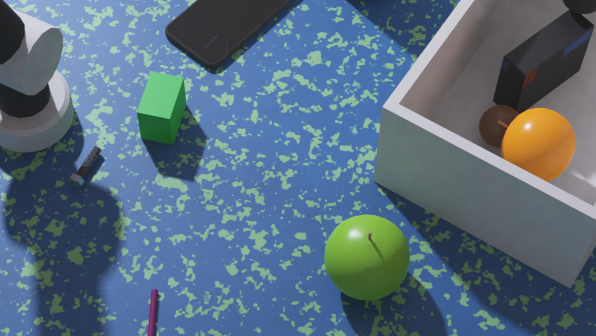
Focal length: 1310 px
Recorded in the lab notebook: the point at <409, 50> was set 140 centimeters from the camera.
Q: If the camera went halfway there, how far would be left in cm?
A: 70
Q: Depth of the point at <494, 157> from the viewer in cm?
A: 117.5
